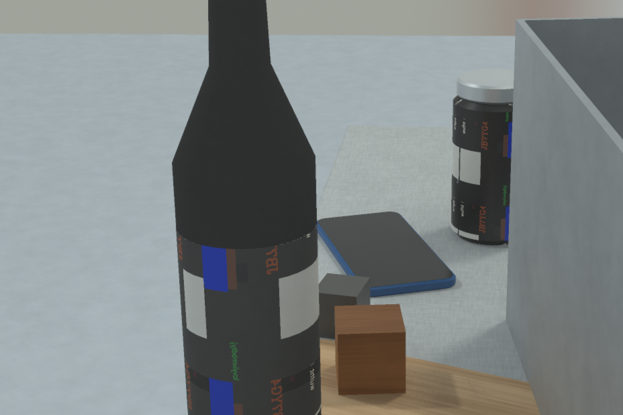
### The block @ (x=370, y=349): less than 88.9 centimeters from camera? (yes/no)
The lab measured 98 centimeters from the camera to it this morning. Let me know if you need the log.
no

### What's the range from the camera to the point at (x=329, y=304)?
about 108.4 centimeters

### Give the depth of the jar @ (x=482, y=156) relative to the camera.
about 125.7 centimeters

